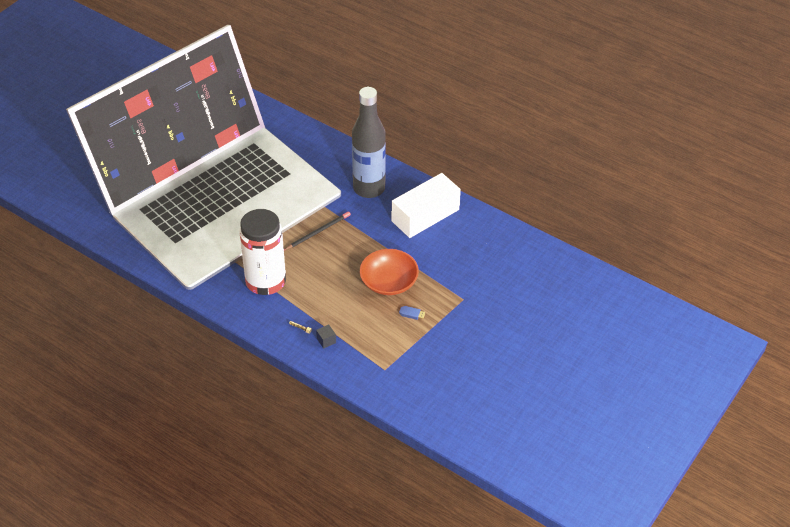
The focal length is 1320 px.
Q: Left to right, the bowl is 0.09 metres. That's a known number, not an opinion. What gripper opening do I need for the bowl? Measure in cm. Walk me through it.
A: True size ≈ 9.0 cm (your figure)
No estimate is needed, so the answer is 9.0 cm.
